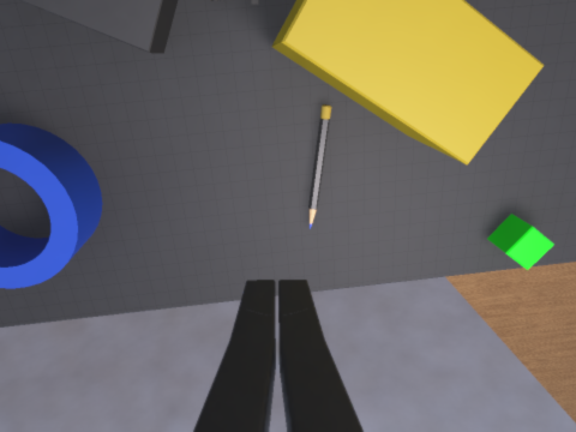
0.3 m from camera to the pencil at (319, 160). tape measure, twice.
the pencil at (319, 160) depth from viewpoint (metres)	0.3
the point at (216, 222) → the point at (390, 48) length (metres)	0.191
